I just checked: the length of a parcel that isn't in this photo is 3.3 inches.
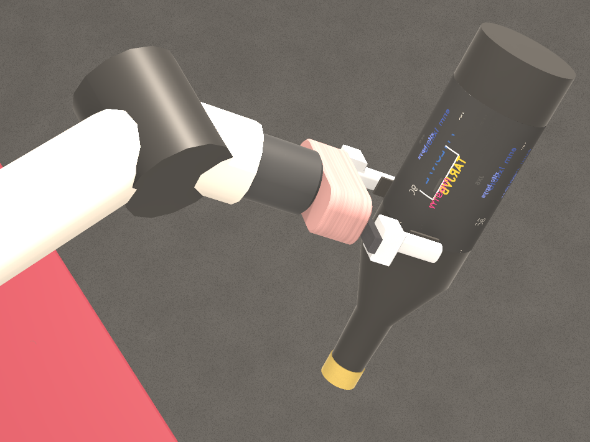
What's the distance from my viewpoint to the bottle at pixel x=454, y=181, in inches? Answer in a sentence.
It's about 37.8 inches away.

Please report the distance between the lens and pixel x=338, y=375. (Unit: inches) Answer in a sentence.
It's roughly 41.6 inches from the lens.

